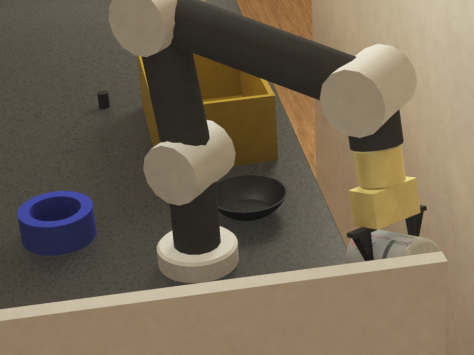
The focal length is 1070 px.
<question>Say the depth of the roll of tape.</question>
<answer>roughly 1.55 meters</answer>
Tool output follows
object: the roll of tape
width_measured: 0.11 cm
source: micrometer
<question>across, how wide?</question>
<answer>Roughly 0.11 meters. The 0.11 cm figure must have the wrong number or unit.</answer>
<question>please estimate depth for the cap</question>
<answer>roughly 2.03 meters</answer>
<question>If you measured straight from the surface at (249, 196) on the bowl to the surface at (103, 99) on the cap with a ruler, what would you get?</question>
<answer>roughly 0.48 meters</answer>
